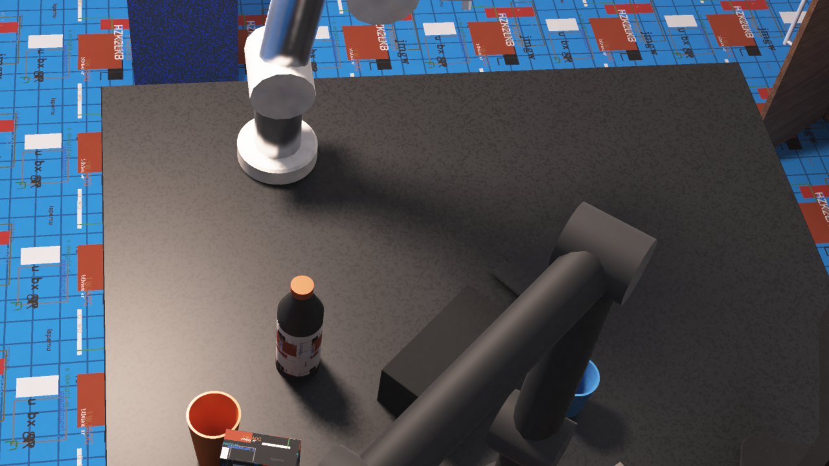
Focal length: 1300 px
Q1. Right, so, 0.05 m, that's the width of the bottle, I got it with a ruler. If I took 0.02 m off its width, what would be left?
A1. 0.03 m

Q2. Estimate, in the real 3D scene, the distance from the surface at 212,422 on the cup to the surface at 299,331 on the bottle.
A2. 0.14 m

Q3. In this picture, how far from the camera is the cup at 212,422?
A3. 1.43 m

